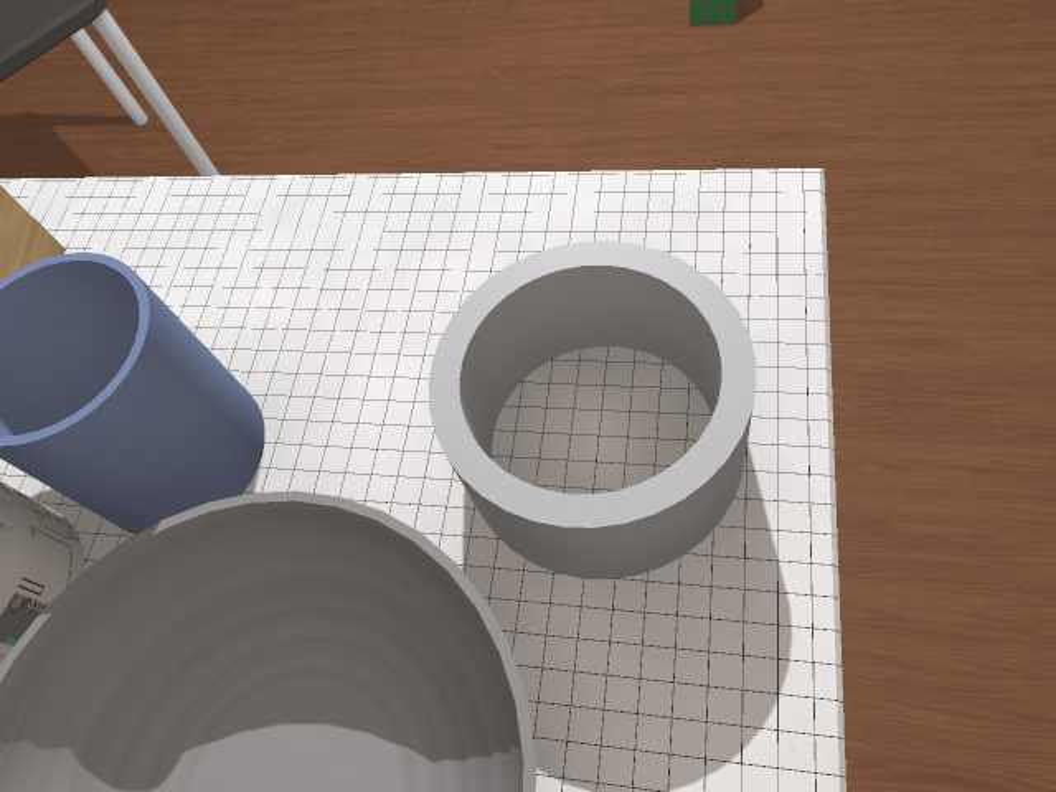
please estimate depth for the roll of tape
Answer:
28.6 centimetres
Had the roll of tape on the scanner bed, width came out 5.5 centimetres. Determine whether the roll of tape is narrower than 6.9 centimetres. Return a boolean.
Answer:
True
